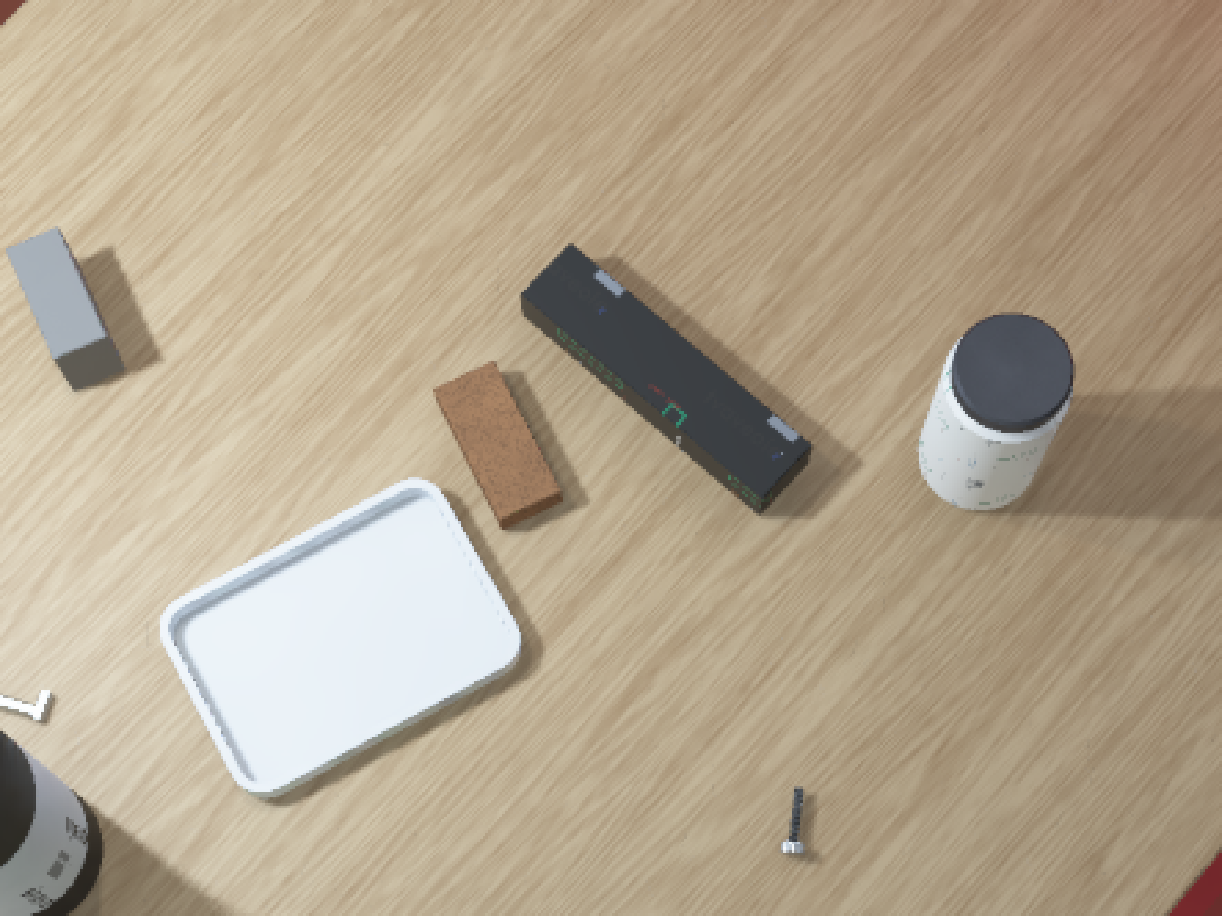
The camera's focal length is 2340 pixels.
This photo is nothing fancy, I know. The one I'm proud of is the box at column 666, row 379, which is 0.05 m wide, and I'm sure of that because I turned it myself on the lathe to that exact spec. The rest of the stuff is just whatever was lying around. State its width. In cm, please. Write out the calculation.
Real size ≈ 5.0 cm (as stated)
No estimate is needed, so the answer is 5.0 cm.
